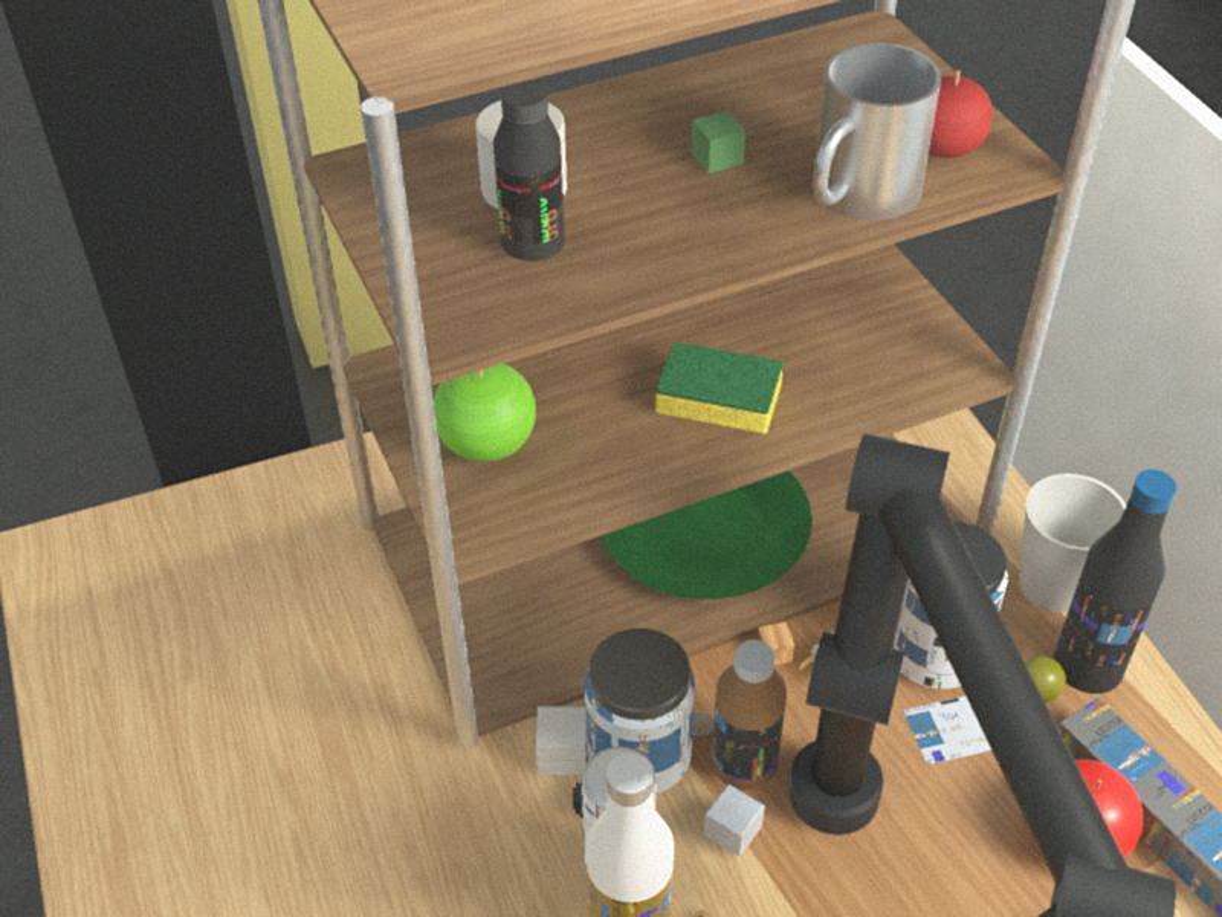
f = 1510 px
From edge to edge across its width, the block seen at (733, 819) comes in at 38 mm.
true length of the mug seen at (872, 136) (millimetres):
120
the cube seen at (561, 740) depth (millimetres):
1200
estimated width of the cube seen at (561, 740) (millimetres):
39
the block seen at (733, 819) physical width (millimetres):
38
